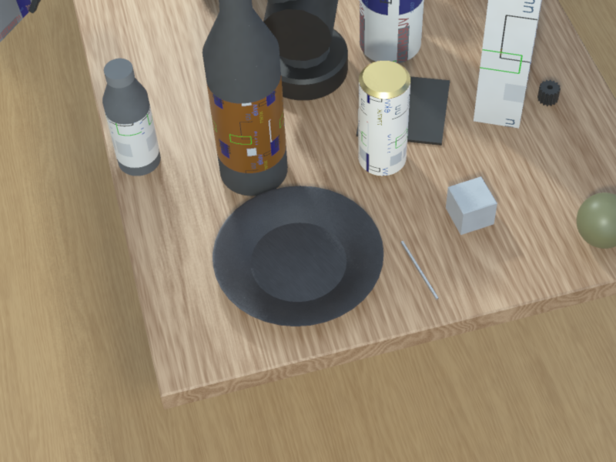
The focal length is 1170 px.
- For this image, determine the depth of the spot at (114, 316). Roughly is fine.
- 209 centimeters
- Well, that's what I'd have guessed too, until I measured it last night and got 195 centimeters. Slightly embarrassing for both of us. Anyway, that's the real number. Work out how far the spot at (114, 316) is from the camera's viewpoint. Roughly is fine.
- 195 centimeters
